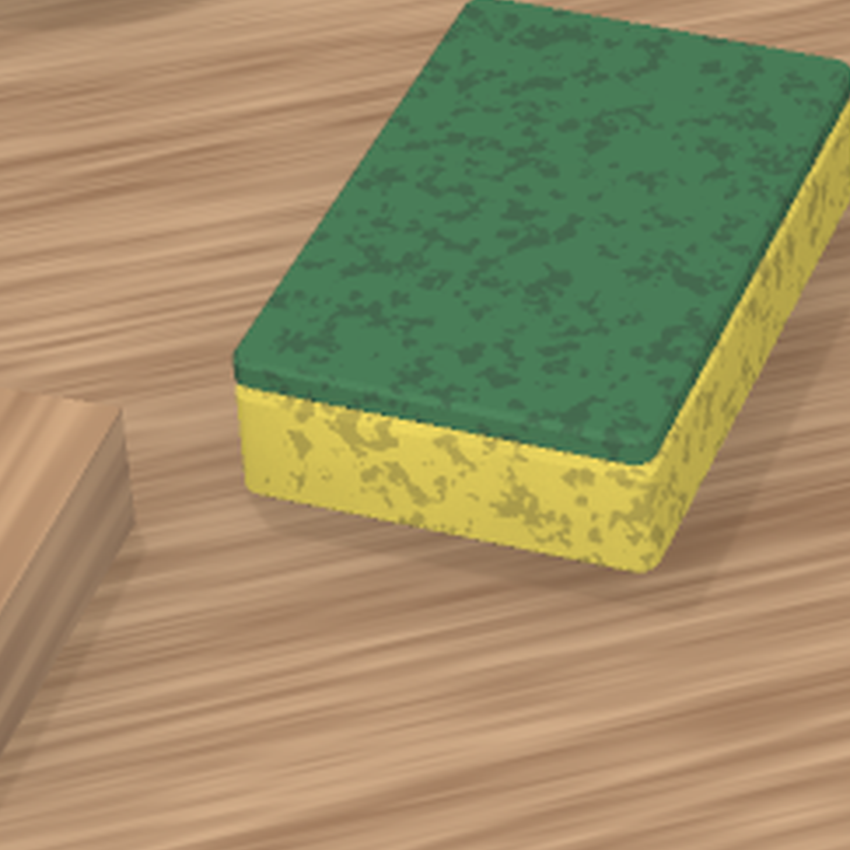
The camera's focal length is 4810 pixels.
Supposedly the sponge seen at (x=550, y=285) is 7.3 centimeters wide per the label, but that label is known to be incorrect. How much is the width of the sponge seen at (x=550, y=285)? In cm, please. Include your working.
Distance ~ 81.6 cm
Edge pixels: (354, 174), (751, 383)
Size in pixels = sqrt((751 - 354)**2 + (383 - 174)**2) = 449 px
Actual size = distance * size in pixels / focal length = 81.6 * 449 / 4810 = 7.6 cm
